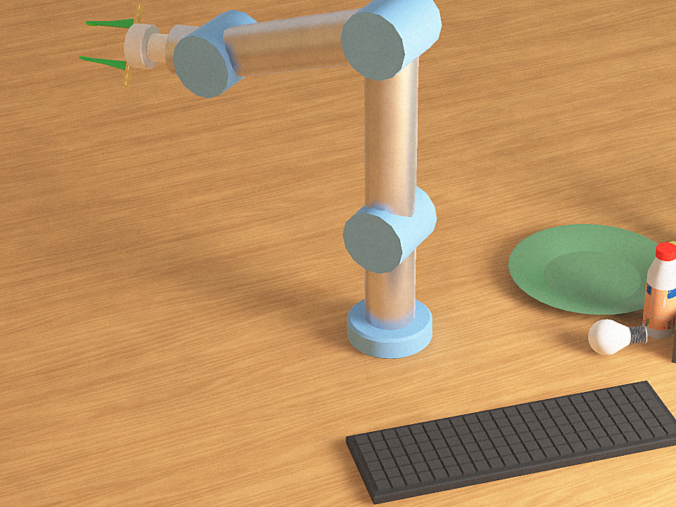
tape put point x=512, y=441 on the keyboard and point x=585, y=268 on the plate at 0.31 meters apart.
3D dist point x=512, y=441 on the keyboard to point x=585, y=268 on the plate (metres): 0.31
